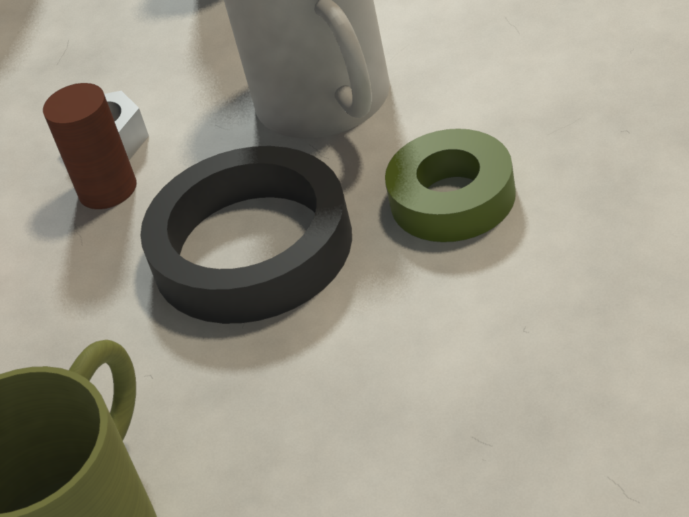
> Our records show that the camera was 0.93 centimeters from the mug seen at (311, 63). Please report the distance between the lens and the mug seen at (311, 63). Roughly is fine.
That 0.93 centimeters doesn't fit this picture. I'd estimate 74 centimeters.
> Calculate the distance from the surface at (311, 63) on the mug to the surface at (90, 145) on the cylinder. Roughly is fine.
12 centimeters
